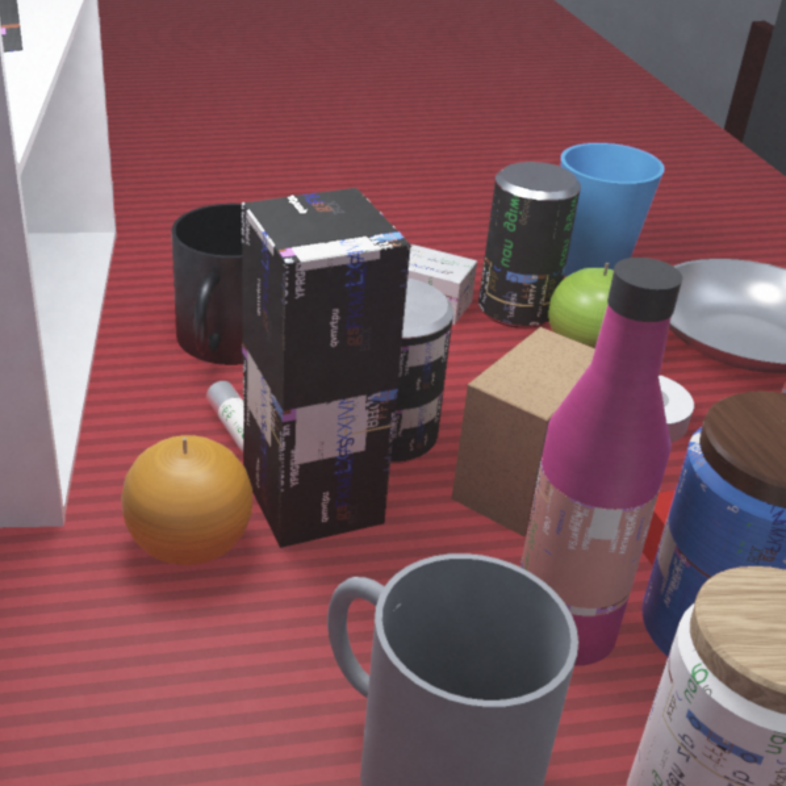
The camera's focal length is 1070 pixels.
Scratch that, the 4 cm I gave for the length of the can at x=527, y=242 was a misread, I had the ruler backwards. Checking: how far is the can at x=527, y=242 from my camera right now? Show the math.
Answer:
Physical span ≈ 13.2 cm
Endpoints: (512, 327), (541, 164)
Span in the image = √((541 − 512)² + (327 − 164)²) = 166 px
Distance = focal length × physical span ÷ span in the image = 1070 × 13.2 ÷ 166 = 85.1 cm
